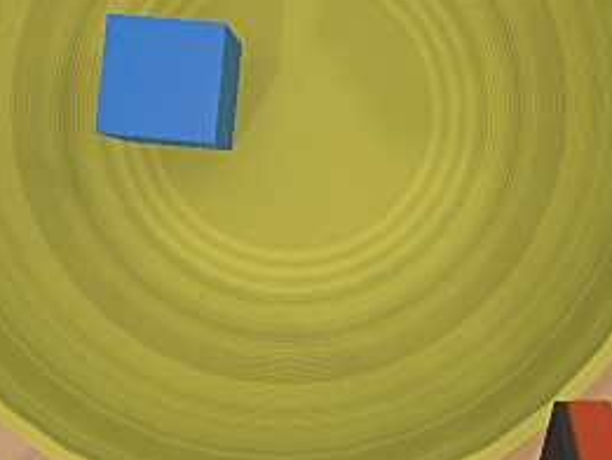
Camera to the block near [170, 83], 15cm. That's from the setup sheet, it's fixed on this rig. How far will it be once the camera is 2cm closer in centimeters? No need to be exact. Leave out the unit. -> 13
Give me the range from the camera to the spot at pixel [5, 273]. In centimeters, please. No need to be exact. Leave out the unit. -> 15
